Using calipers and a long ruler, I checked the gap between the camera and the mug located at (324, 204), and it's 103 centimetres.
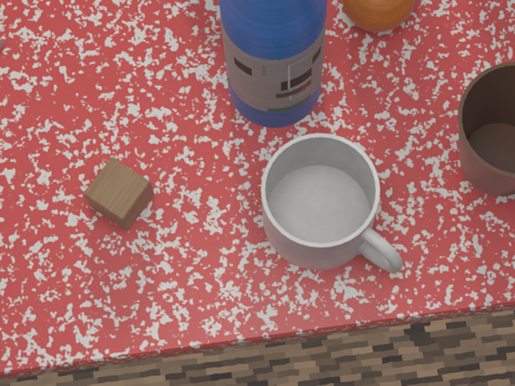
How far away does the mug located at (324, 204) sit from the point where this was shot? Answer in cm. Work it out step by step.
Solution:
Depth ≈ 103.0 cm (given)
Answer: 103.0 cm
